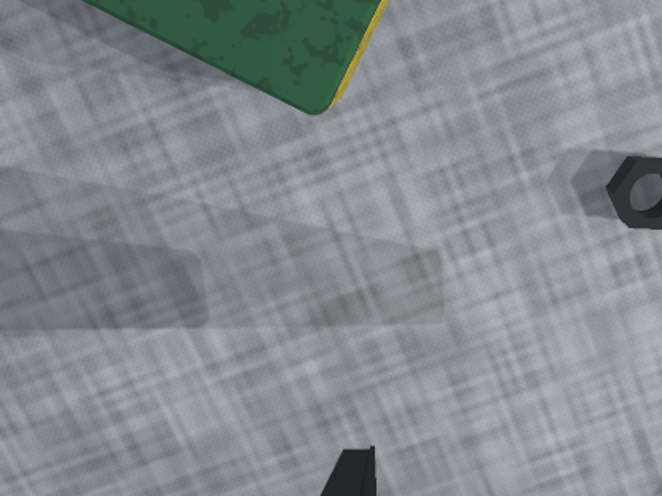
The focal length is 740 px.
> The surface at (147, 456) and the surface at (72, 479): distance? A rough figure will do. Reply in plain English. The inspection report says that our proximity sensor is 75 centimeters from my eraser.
Just about 2 centimeters.
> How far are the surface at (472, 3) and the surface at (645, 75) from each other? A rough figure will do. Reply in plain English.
Roughly 4 centimeters in a straight line.
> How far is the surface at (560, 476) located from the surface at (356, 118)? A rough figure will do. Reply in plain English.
approx 11 centimeters
